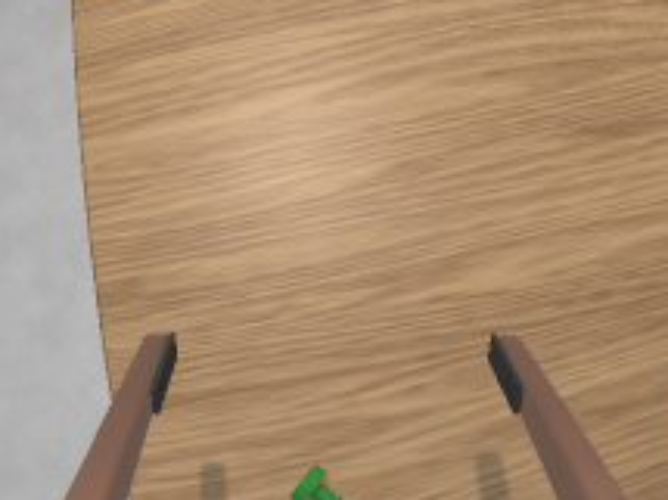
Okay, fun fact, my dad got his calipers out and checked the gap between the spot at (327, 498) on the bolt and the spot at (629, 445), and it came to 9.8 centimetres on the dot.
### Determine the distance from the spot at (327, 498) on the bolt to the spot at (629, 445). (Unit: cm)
9.8 centimetres.

